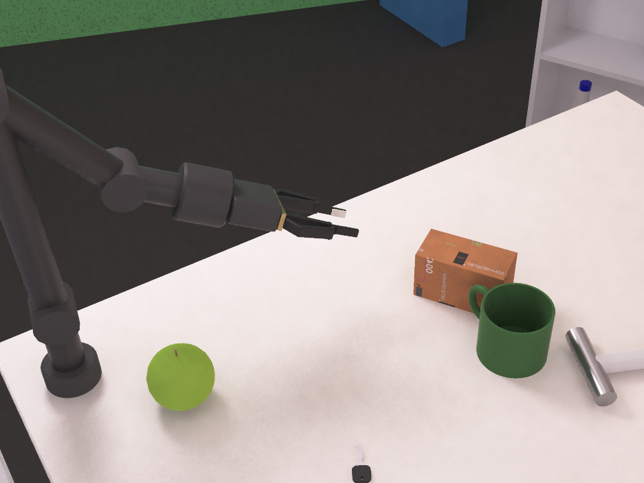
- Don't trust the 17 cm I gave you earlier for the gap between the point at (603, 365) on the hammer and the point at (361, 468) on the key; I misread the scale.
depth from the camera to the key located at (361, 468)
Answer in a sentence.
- The depth at the key located at (361, 468) is 107.2 cm.
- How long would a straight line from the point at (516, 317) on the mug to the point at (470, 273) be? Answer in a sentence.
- Taking depth into account, the point at (516, 317) on the mug and the point at (470, 273) are 8.4 cm apart.
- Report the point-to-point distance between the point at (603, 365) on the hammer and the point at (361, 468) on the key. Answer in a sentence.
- Measured in 3D, the distance from the point at (603, 365) on the hammer to the point at (361, 468) on the key is 33.6 cm.
